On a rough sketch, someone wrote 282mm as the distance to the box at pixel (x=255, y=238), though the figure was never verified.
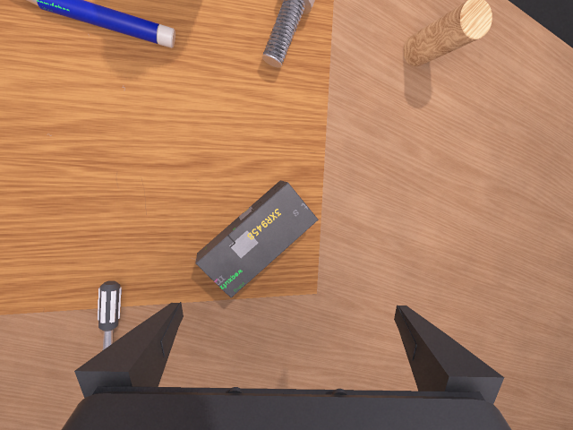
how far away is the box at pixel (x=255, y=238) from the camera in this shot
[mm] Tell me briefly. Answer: The depth is 277mm.
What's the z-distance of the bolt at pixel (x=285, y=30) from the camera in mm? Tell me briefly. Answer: Somewhere near 263mm.
